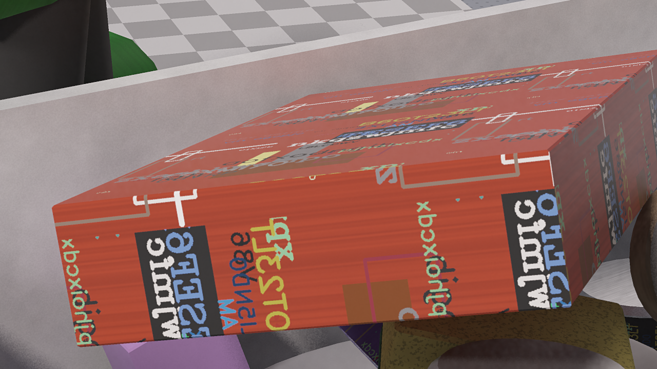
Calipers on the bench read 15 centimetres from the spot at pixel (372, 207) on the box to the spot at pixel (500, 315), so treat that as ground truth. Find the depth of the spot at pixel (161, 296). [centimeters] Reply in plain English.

The spot at pixel (161, 296) has a depth from the camera of 65.4 centimetres.

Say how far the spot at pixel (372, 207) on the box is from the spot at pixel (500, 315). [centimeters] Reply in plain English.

From the spot at pixel (372, 207) on the box to the spot at pixel (500, 315) it is 15 centimetres.

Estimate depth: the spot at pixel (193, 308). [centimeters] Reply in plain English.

The distance from the camera to the spot at pixel (193, 308) is 65.1 centimetres.

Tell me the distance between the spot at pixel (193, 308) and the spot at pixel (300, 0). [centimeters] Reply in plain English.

A straight line from the spot at pixel (193, 308) to the spot at pixel (300, 0) would be 107.3 centimetres long.

